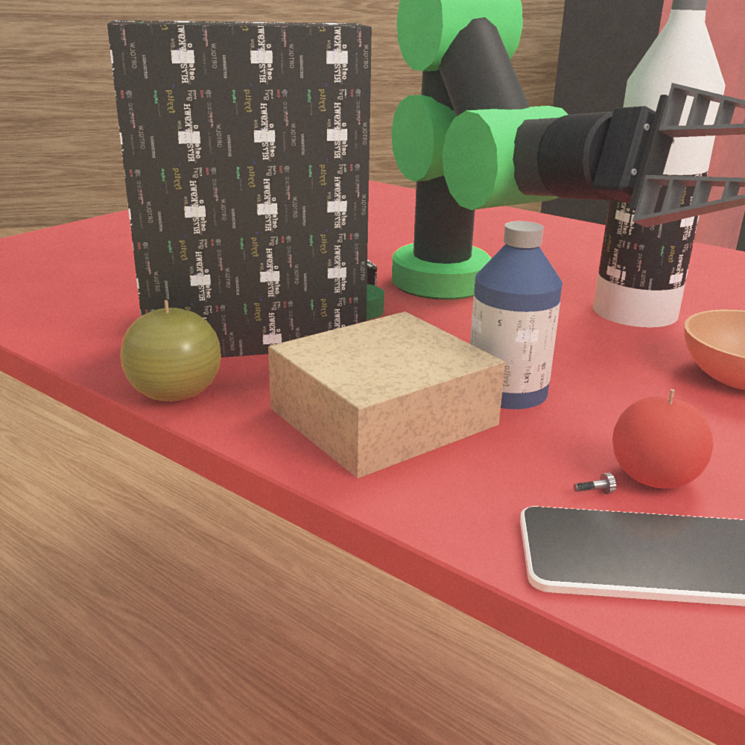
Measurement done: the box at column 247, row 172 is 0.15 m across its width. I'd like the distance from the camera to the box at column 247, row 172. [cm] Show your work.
Physical span ≈ 15.0 cm (your figure)
Endpoints: (126, 188), (368, 191)
Apparent span = √((368 − 126)² + (191 − 188)²) = 242 px
Focal length ≈ 790 px
Distance from the camera = focal length × physical span / apparent span = 790 × 15.0 / 242 = 49.0 cm
